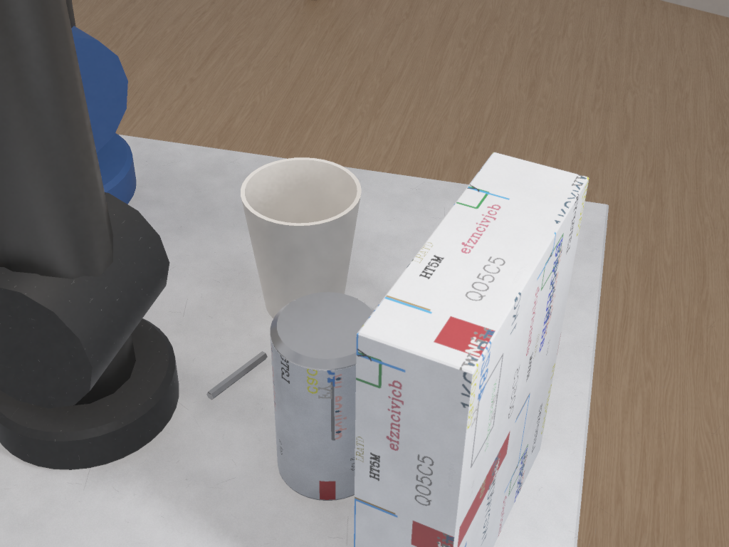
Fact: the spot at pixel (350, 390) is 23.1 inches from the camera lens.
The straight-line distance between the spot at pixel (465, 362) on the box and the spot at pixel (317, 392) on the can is 6.6 inches.
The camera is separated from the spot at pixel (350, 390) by 23.1 inches.
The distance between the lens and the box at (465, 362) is 17.1 inches.
